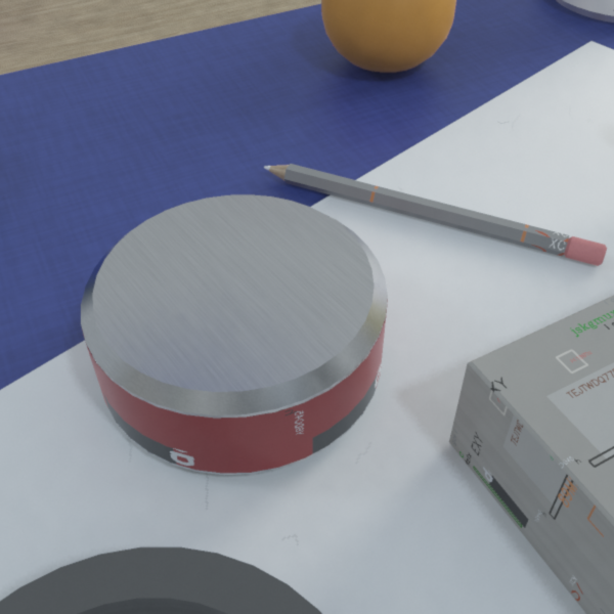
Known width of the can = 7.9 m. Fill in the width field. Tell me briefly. 7.9 m can't be right. It looks like about 7.9 centimeters.
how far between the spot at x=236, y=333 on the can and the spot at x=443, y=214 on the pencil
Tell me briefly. That's roughly 11.1 centimeters.
